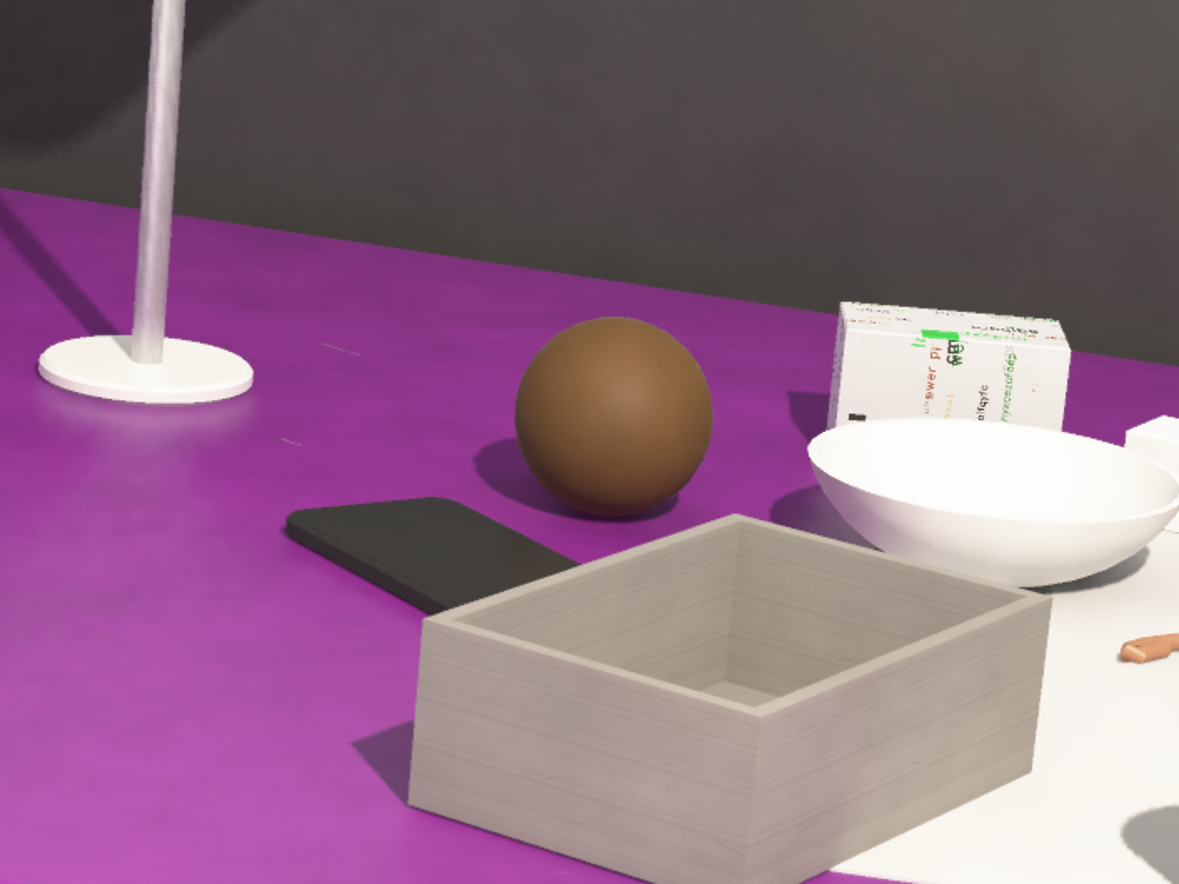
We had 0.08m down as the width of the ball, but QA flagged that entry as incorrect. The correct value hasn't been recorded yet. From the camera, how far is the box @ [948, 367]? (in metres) 1.68m
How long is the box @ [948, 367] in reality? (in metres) 0.09m
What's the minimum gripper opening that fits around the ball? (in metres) 0.07m
